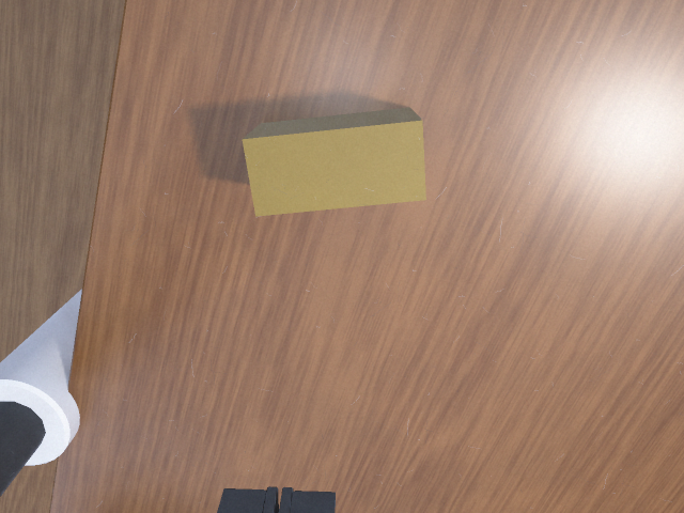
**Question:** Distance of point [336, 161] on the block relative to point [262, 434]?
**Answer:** About 271mm, straight-line.

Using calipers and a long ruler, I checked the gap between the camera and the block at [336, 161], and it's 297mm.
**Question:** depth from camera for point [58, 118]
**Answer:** That's 1041mm.

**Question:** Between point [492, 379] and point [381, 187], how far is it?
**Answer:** 217mm

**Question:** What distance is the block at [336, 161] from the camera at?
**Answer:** 297mm from the camera.

